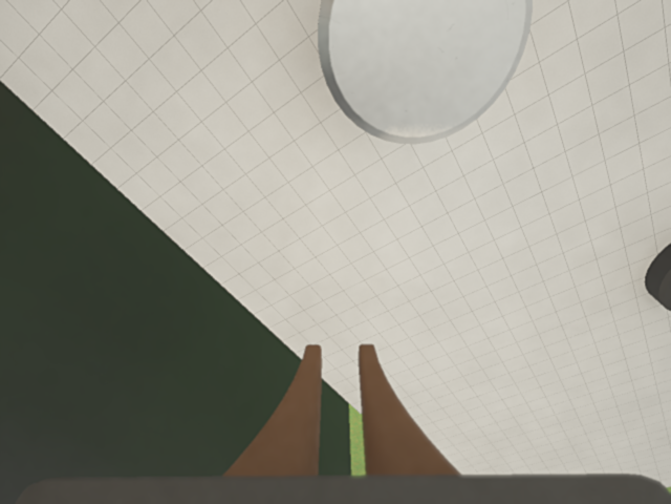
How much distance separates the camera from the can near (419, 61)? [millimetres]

Approximately 123mm

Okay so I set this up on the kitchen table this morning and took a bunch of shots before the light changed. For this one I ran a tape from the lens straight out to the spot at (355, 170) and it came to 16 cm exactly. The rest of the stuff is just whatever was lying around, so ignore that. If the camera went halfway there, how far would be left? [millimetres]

80mm

